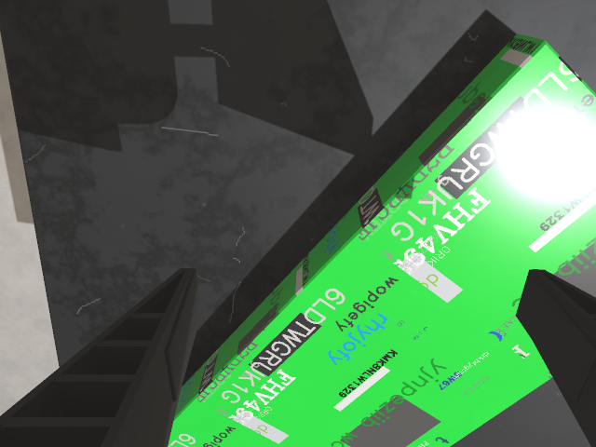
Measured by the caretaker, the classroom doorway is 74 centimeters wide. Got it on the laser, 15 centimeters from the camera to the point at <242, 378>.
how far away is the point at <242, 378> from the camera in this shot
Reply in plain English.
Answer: Using the given value, 15 centimeters.
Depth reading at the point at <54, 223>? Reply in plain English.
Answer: 14.3 centimeters.
